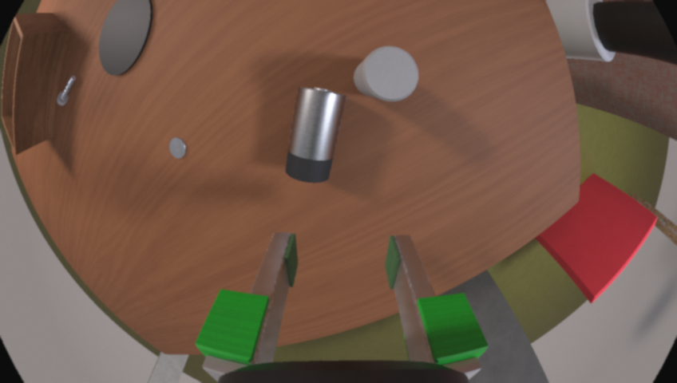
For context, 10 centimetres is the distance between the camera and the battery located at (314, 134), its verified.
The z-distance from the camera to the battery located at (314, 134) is 10 centimetres.
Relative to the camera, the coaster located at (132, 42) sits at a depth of 9 centimetres.
